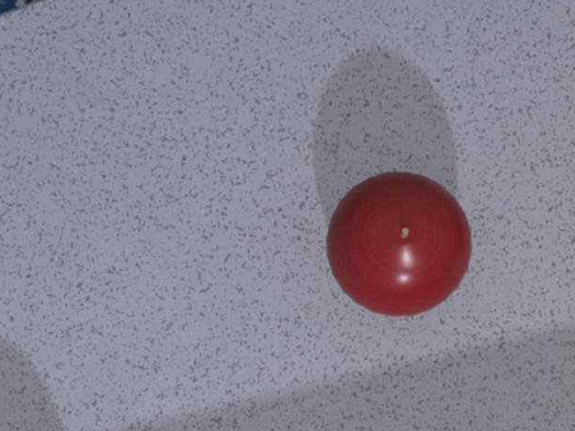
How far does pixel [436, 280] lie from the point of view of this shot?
25 in
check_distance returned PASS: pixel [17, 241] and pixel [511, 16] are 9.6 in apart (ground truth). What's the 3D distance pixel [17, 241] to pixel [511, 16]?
9.6 in
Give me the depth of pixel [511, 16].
27.8 in
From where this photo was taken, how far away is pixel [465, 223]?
25.6 in
